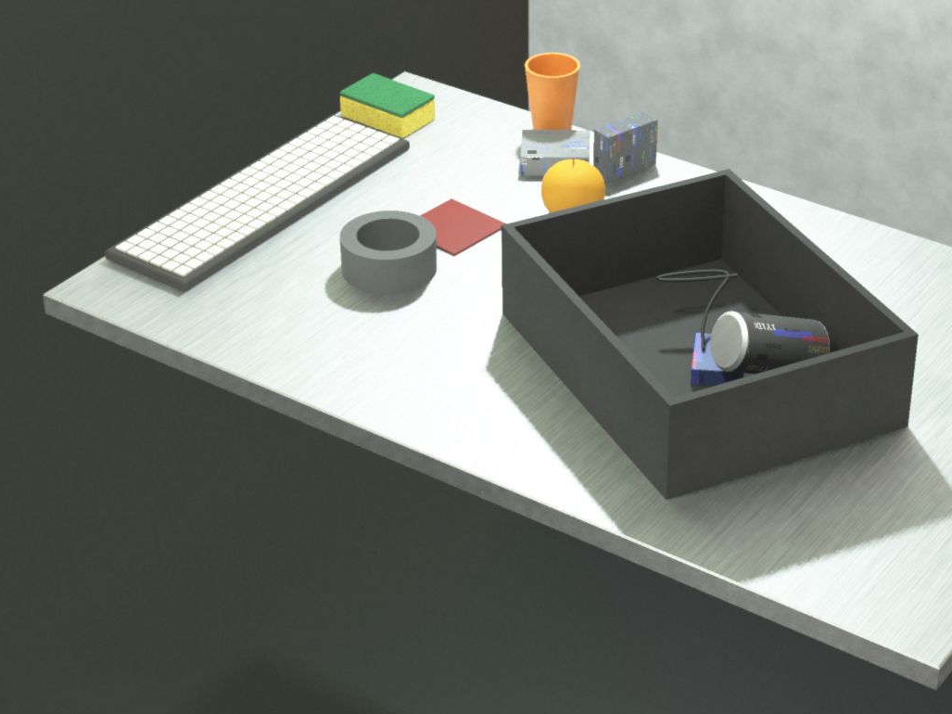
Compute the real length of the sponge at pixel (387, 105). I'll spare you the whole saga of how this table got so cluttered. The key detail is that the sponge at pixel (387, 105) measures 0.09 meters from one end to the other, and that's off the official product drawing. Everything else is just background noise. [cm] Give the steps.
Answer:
Actual size = 9.0 cm (from the question)
No estimate is needed, so the answer is 9.0 cm.
